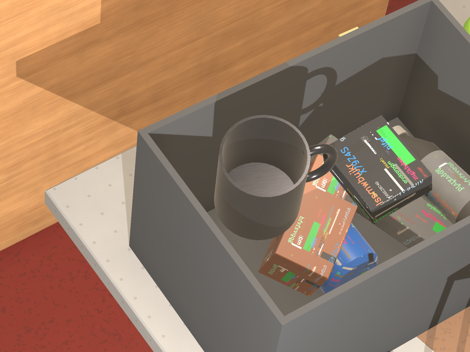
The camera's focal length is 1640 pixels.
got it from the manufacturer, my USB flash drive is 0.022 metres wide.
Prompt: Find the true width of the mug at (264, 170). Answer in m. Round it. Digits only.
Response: 0.1

